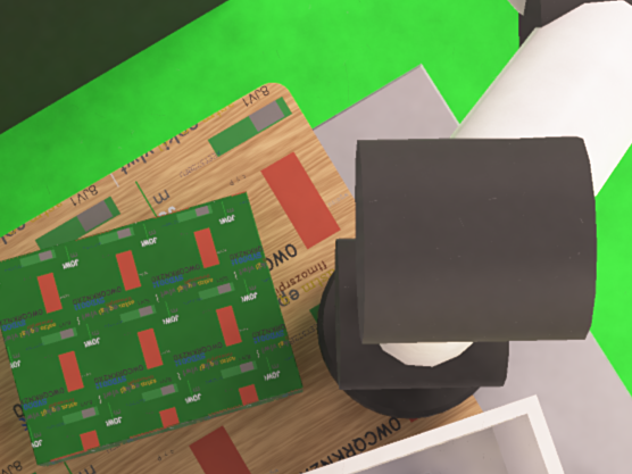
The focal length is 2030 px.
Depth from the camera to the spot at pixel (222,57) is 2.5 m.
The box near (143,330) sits 1.48 m from the camera.
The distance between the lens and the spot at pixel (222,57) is 2.5 m.
